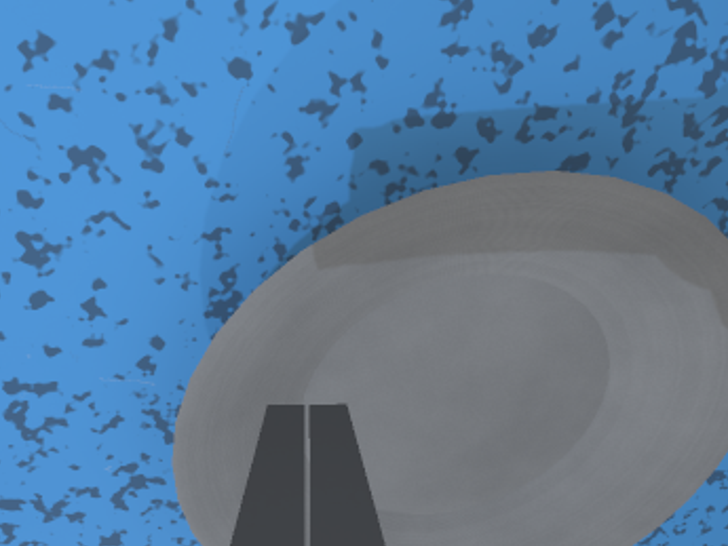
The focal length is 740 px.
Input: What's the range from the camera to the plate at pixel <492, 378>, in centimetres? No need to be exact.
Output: The depth is 23 cm.
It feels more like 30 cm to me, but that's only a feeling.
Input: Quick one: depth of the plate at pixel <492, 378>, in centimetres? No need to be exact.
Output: The camera is 23 cm from the plate at pixel <492, 378>.
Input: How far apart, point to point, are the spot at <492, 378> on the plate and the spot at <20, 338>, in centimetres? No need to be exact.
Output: Around 14 cm, point to point.
